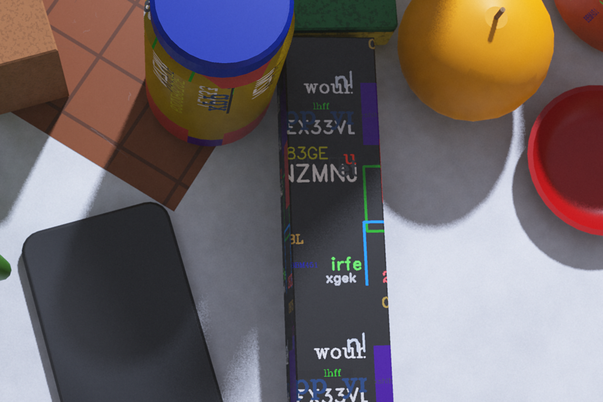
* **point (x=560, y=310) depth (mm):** 574
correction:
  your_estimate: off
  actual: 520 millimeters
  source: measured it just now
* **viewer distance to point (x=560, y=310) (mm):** 520
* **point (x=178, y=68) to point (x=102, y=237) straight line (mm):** 106
